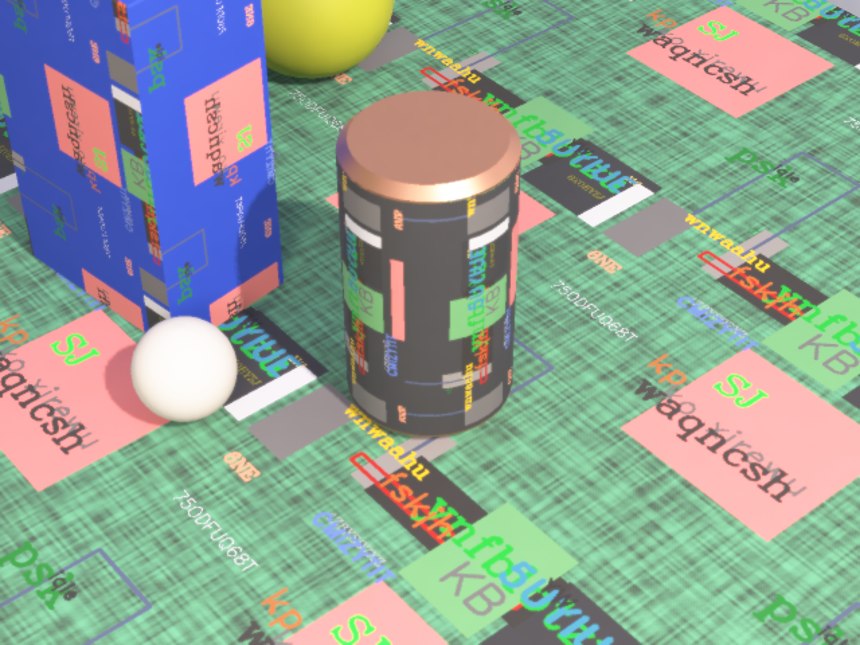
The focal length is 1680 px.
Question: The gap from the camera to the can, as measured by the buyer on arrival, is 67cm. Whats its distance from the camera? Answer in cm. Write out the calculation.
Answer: Depth = 67.0 cm (as stated)
No estimate is needed, so the answer is 67.0 cm.
